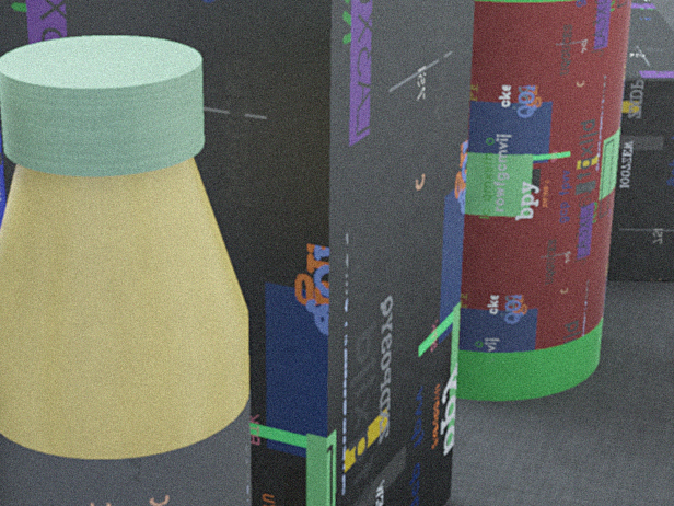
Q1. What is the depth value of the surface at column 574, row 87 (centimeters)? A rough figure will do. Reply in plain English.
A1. That's 38 cm.

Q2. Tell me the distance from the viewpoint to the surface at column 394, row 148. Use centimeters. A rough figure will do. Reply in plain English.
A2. I'd say 29 cm.

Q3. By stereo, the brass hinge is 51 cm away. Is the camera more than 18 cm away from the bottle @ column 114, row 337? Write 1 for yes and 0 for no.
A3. 1

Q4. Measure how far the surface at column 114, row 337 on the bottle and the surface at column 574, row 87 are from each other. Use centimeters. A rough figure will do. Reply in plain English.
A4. Approximately 20 cm.

